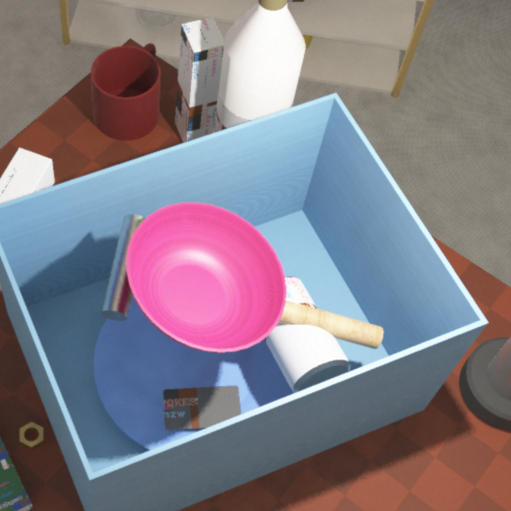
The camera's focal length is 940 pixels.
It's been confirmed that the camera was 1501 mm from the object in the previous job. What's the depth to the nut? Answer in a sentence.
The camera is separated from the nut by 1049 mm.

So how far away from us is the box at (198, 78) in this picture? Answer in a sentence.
The distance between the lens and the box at (198, 78) is 1132 mm.

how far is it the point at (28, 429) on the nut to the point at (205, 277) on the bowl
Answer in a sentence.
As the crow flies, the point at (28, 429) on the nut to the point at (205, 277) on the bowl is 268 mm.

